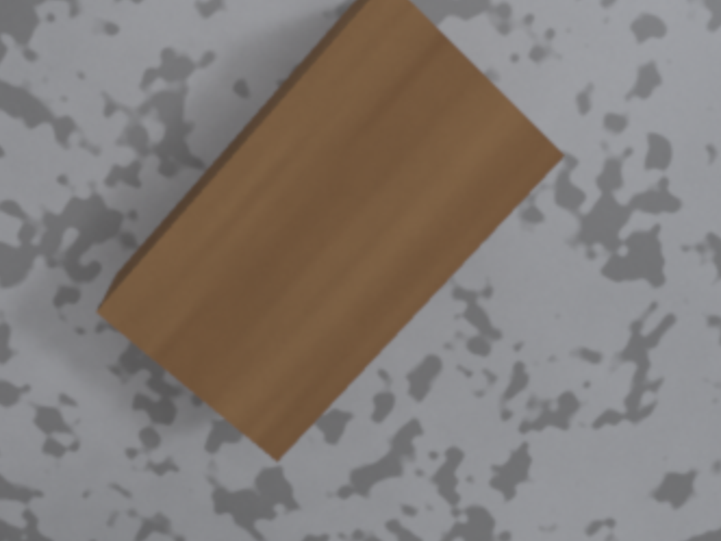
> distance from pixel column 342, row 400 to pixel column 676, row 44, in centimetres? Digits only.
9.2
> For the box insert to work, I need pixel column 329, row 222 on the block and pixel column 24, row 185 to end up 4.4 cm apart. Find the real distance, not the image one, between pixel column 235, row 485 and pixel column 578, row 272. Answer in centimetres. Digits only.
8
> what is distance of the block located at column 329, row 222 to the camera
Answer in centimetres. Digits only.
15.5
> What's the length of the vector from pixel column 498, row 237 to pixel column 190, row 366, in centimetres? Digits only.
7
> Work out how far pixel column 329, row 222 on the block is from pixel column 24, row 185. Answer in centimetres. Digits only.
6.3
